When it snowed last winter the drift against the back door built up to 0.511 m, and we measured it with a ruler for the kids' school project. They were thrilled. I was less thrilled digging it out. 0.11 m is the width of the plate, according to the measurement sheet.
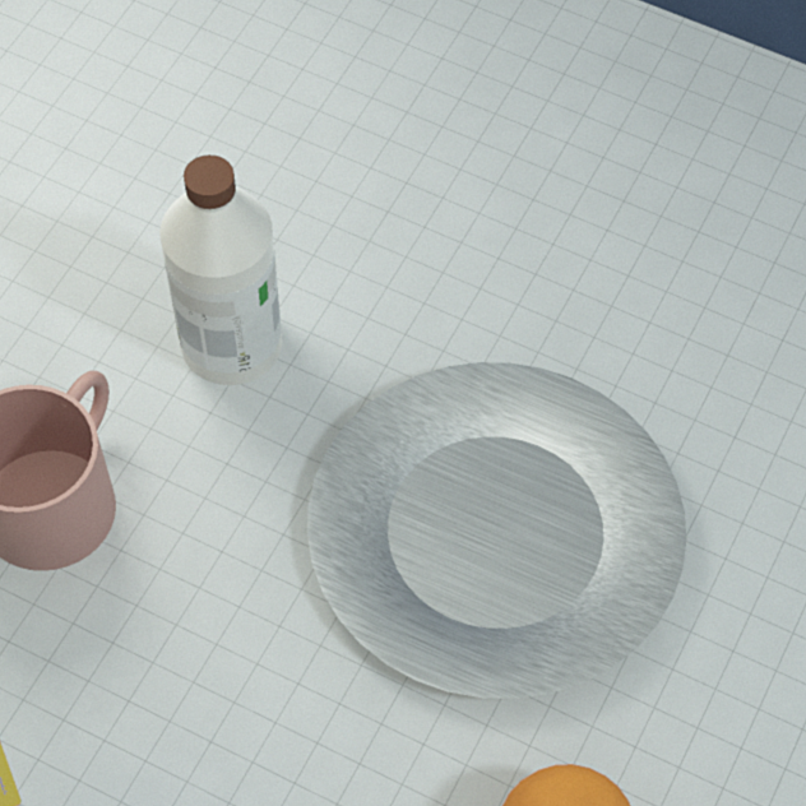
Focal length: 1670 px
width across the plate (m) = 0.11
